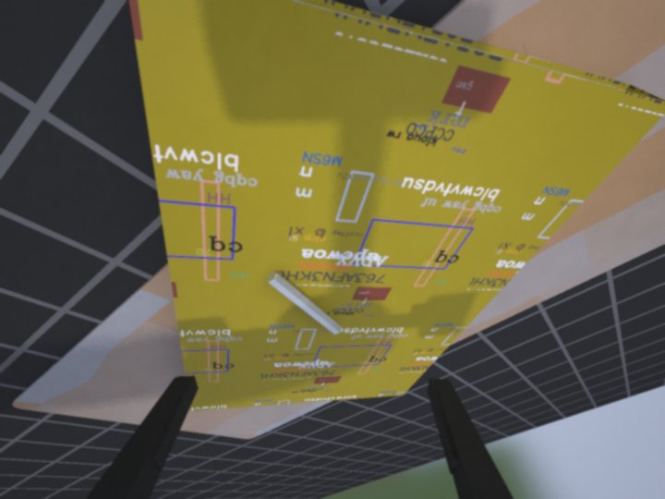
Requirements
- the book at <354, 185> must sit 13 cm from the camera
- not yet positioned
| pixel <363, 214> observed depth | 12.4 cm |
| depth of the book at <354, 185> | 11.3 cm |
